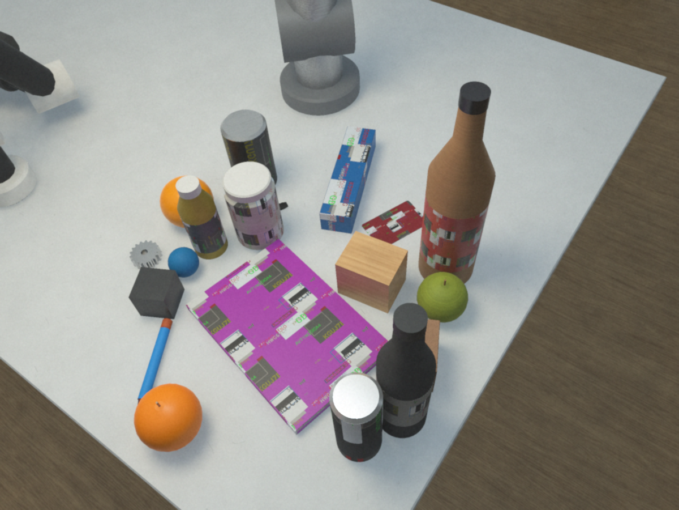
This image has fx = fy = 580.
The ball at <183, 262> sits 31.1 inches from the camera.
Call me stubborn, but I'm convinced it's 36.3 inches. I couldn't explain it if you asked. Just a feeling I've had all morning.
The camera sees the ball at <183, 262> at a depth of 31.1 inches.
